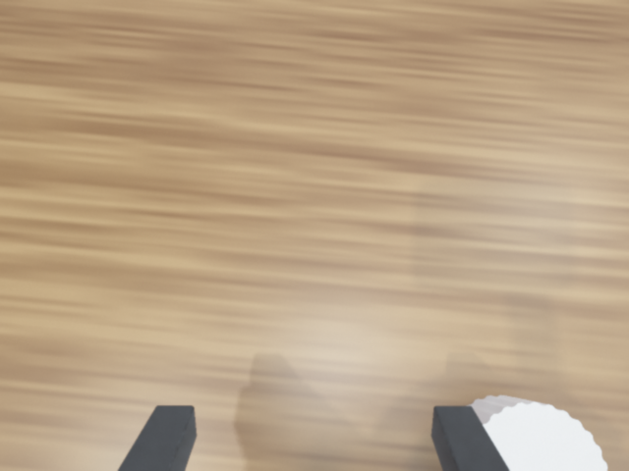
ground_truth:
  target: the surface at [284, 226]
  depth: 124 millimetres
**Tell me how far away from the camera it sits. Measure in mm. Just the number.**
124

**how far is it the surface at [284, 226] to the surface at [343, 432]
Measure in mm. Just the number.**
54

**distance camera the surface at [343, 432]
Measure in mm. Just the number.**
111

